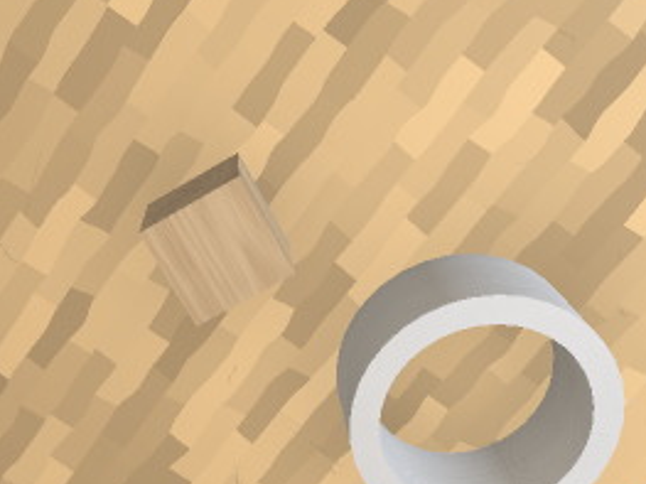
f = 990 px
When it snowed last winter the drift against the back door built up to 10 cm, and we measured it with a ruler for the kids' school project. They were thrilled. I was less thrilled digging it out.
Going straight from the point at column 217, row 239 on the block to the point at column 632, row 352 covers 18 cm.
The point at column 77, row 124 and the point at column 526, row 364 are 20 cm apart.
